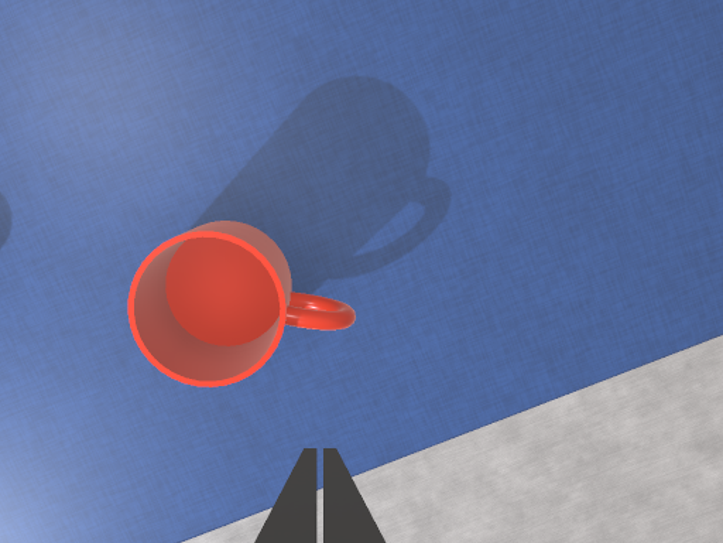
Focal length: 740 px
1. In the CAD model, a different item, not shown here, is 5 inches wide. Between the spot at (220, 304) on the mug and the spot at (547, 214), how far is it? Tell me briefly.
Somewhere around 8 inches.
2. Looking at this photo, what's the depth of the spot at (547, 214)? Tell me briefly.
It's about 18 inches away.
